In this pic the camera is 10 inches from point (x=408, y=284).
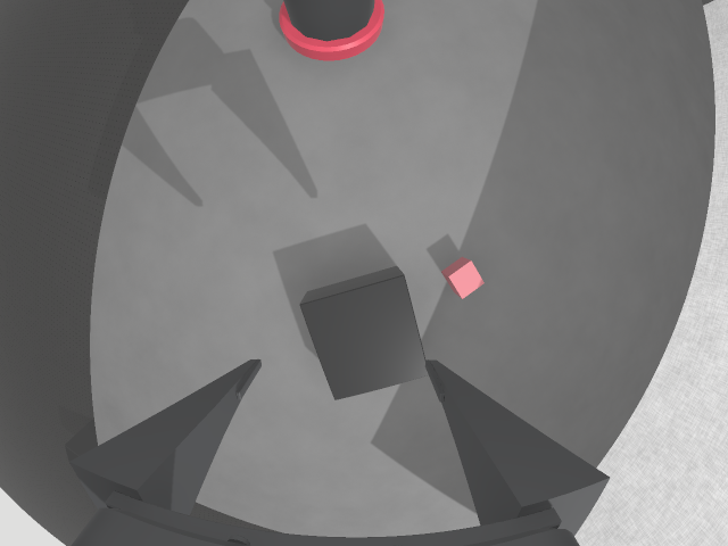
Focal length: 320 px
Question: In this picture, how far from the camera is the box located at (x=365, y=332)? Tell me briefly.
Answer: Depth: 8.6 inches.

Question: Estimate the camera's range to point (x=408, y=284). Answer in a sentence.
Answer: The answer is 10 inches.

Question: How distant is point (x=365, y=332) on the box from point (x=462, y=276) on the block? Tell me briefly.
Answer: Straight line: 3.3 inches.

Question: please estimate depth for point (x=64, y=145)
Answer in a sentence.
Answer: The camera is 33.7 inches from point (x=64, y=145).

